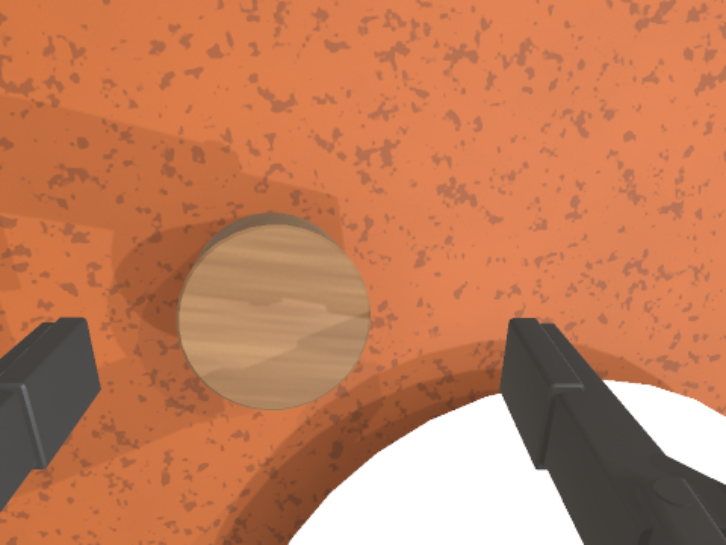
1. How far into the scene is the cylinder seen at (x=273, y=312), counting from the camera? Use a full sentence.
Seen from the camera, the cylinder seen at (x=273, y=312) lies at a depth of 145 millimeters.
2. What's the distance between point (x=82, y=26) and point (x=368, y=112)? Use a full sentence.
In the real scene, point (x=82, y=26) and point (x=368, y=112) are separated by 87 millimeters, point to point.
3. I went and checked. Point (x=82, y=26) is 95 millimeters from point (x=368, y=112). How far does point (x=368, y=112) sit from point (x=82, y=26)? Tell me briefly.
The 3D distance between point (x=82, y=26) and point (x=368, y=112) comes to 95 millimeters.
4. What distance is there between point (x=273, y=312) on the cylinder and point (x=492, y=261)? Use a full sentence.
A straight line from point (x=273, y=312) on the cylinder to point (x=492, y=261) would be 93 millimeters long.
